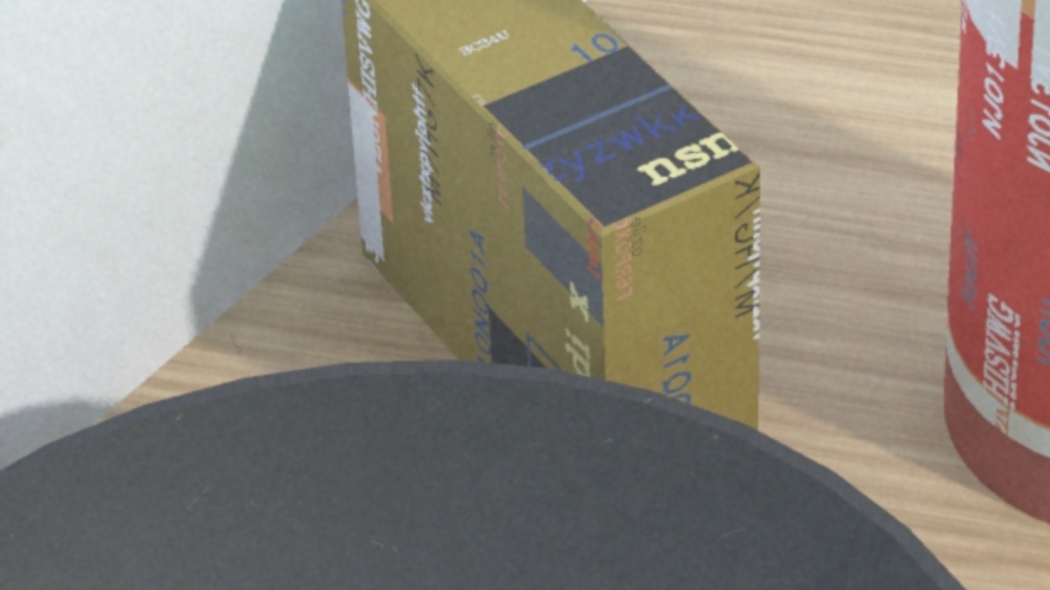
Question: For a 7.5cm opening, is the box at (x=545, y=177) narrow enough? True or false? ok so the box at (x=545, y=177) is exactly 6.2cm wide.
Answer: True.

